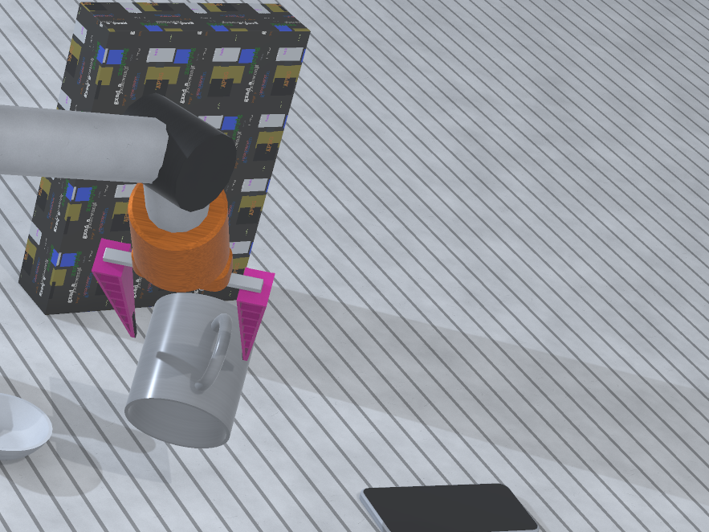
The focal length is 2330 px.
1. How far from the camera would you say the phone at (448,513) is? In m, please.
1.95
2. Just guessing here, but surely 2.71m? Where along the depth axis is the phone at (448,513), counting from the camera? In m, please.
1.95
